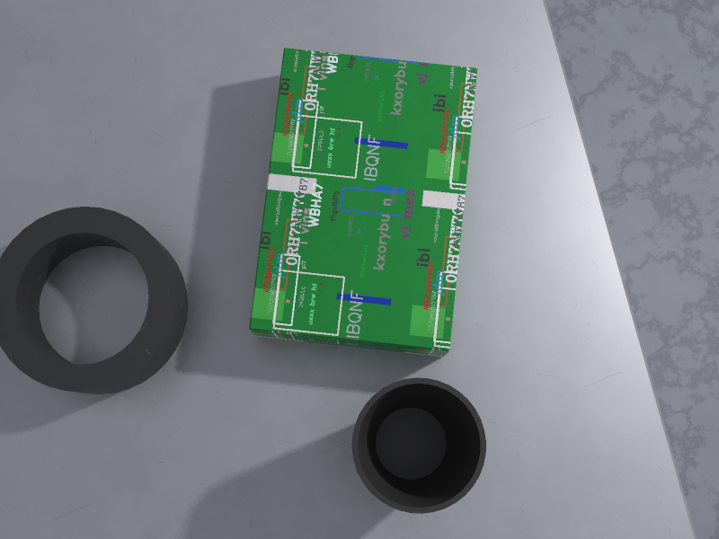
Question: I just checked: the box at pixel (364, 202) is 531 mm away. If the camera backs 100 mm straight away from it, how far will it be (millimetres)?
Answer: 631

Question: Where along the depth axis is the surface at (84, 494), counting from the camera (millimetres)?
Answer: 552

